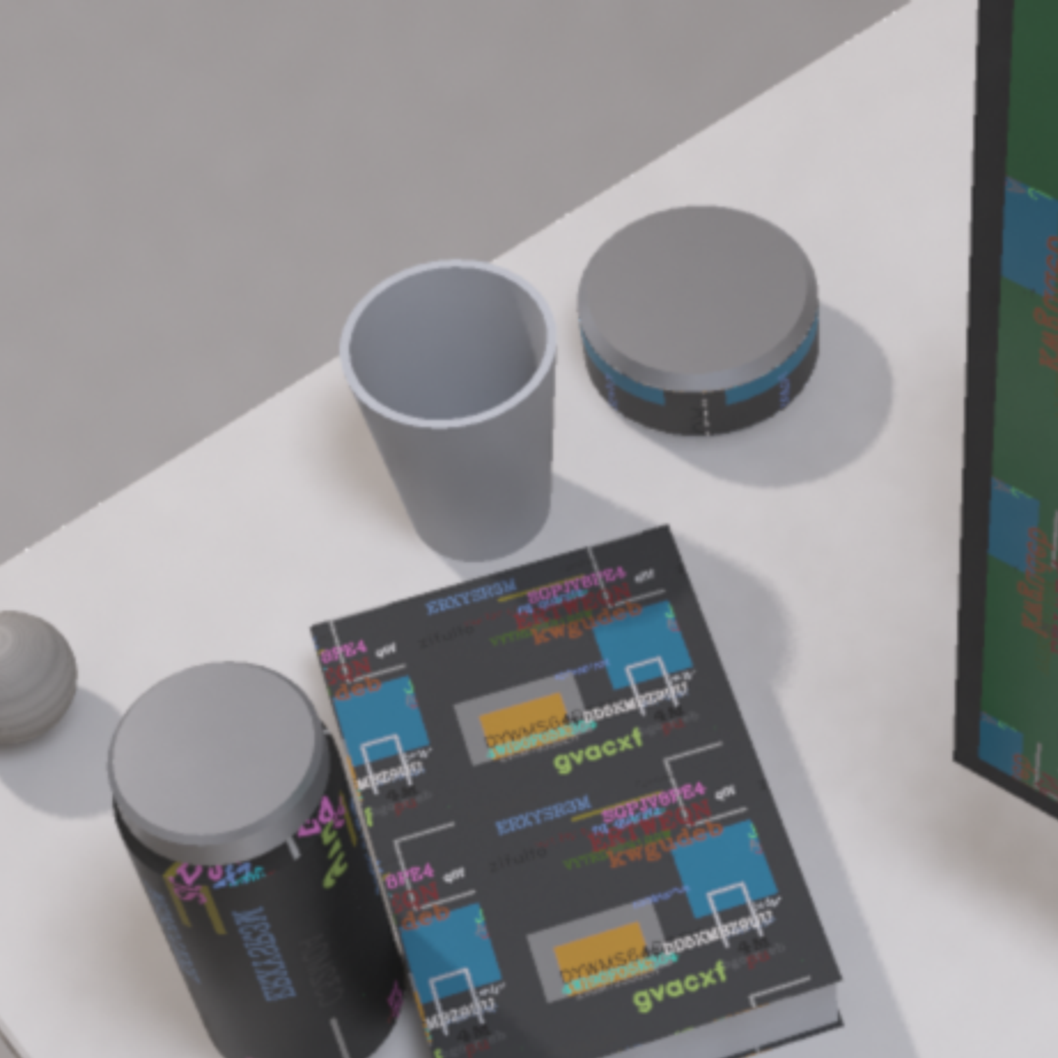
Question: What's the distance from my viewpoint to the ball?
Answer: 92.4 cm

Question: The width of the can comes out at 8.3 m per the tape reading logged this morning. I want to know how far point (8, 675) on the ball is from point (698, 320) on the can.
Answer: 26.1 cm

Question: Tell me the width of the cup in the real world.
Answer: 6.3 cm

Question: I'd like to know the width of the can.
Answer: Roughly 8.3 cm. The 8.3 m figure must have the wrong number or unit.

